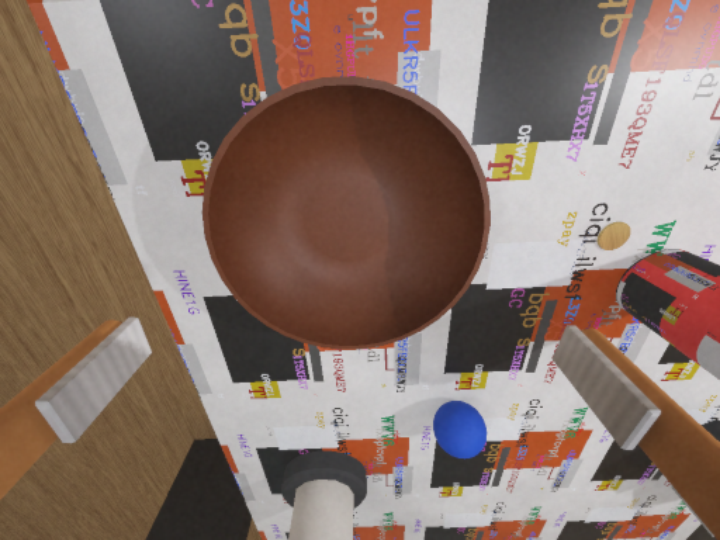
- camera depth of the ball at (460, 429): 24 centimeters
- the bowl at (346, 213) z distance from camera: 18.6 centimeters
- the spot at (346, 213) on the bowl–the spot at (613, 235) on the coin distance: 17.7 centimeters
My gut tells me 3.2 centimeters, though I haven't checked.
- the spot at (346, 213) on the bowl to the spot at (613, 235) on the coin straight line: 17.7 centimeters
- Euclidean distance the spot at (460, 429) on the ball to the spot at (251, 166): 24.3 centimeters
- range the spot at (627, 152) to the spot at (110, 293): 148.1 centimeters
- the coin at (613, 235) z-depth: 19.8 centimeters
